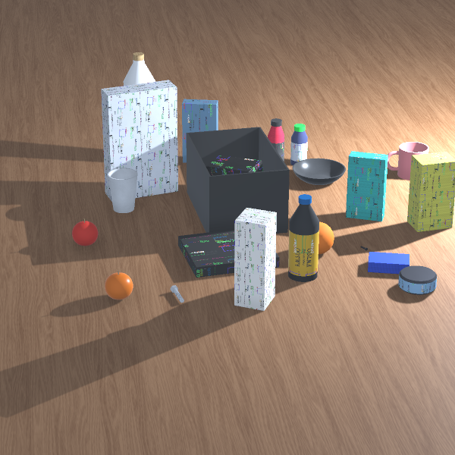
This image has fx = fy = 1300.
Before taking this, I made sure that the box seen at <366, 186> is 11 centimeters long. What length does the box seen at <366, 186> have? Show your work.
Real span ≈ 11.0 cm (as stated)
Answer: 11.0 cm
